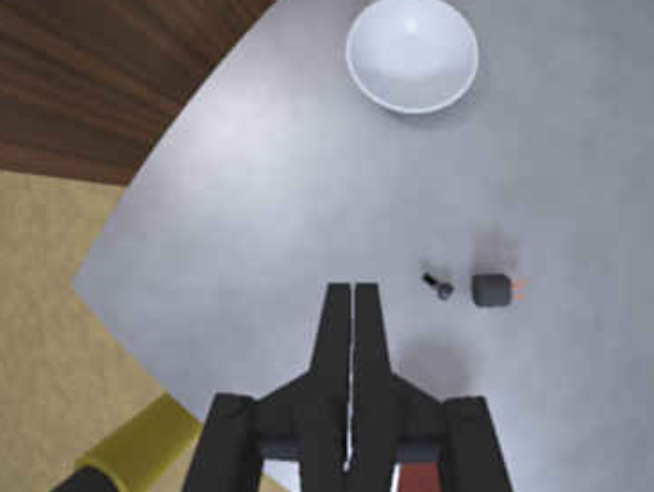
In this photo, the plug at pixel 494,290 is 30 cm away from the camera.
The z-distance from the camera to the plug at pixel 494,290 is 30 cm.
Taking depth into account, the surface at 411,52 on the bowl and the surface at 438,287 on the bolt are 20.7 cm apart.
